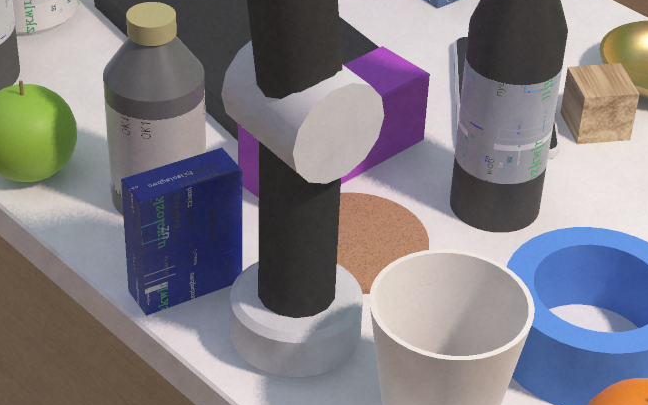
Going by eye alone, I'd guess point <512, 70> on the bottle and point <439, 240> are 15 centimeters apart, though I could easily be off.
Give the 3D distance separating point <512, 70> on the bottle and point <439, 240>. Around 13 centimeters
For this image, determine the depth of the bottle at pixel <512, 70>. Around 87.7 centimeters
